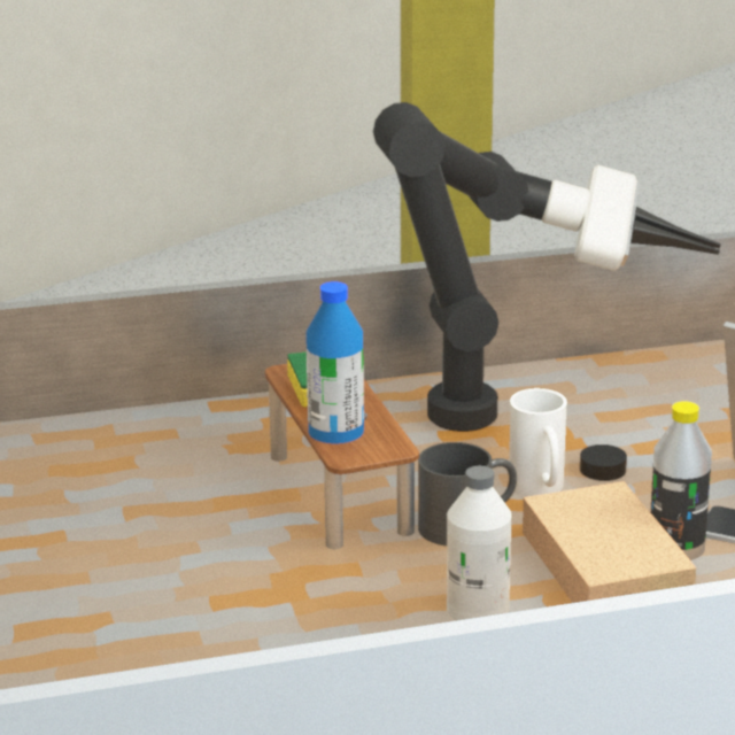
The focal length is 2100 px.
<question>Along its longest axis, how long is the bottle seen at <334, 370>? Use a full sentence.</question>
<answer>The true length of the bottle seen at <334, 370>, not its pixel size, is 0.19 m.</answer>
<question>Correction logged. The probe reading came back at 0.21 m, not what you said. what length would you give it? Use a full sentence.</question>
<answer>The longest visible dimension of the bottle seen at <334, 370> is 0.21 m.</answer>
